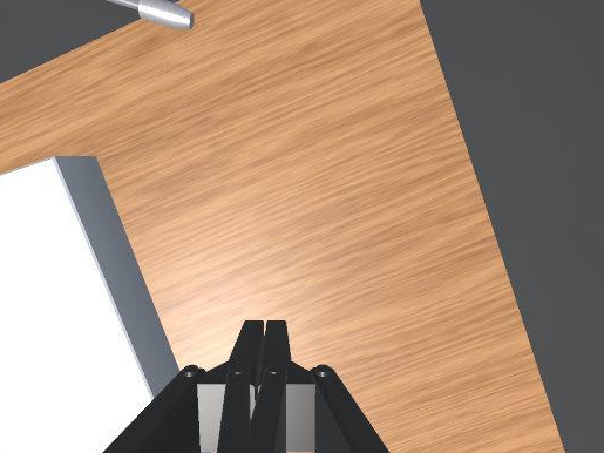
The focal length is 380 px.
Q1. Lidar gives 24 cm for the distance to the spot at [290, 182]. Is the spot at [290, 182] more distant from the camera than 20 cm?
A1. Yep.

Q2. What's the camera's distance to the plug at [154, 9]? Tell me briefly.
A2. The plug at [154, 9] is at a depth of 21 cm.

